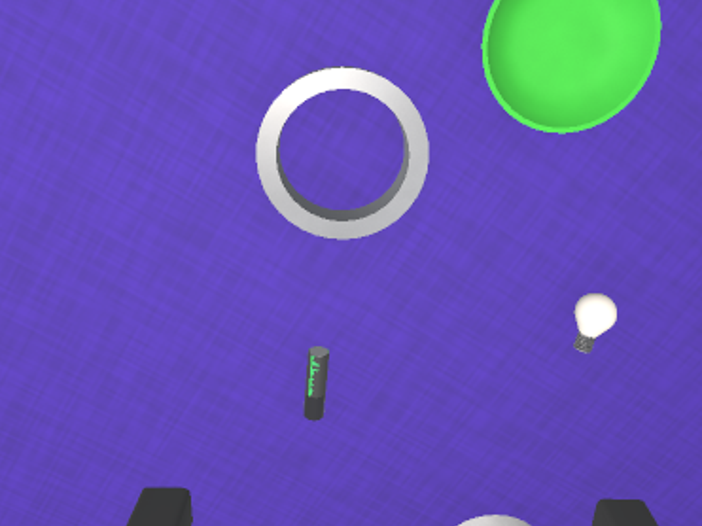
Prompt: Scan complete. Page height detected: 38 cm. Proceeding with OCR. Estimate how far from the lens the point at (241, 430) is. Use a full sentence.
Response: The point at (241, 430) is at a depth of 42.4 cm.

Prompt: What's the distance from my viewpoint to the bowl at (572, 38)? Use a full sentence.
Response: Seen from the camera, the bowl at (572, 38) lies at a depth of 33.3 cm.

